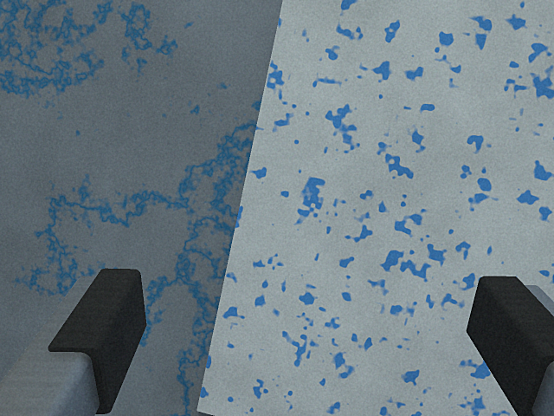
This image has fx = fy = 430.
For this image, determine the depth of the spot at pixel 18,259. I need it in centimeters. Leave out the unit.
18.1

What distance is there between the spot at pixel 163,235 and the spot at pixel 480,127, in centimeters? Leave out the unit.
12.7

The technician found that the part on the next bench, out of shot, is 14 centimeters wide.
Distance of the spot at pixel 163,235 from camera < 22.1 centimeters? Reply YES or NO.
YES

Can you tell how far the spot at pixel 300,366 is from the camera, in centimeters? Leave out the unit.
17

